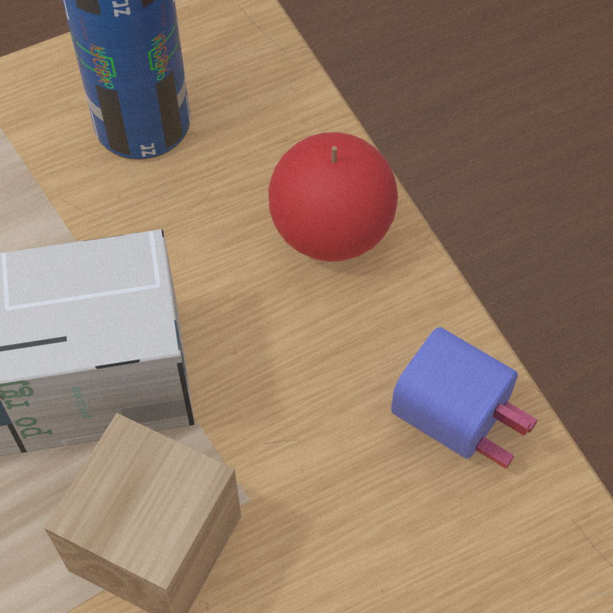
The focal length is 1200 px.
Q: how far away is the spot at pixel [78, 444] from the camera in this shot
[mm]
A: 569
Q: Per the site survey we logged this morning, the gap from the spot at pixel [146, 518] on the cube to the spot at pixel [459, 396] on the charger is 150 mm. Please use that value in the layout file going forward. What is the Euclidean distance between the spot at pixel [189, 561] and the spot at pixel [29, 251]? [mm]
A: 156
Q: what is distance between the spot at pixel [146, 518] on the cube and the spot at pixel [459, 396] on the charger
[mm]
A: 150
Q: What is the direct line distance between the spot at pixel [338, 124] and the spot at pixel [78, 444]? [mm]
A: 229
